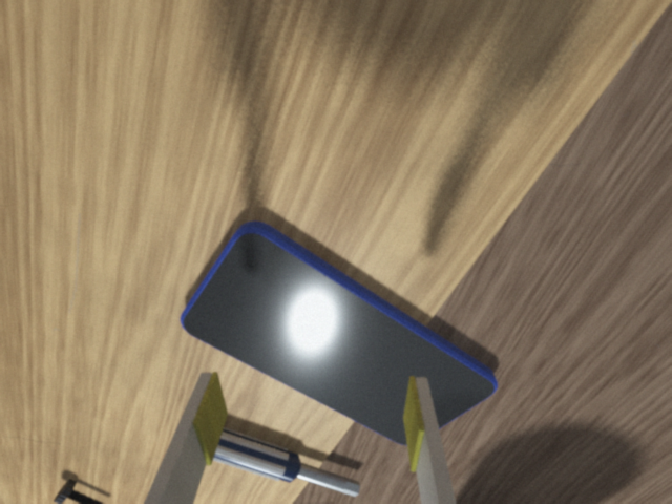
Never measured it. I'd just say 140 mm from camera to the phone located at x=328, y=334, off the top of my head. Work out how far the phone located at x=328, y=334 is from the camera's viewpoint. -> 161 mm.
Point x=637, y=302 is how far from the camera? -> 154 mm.
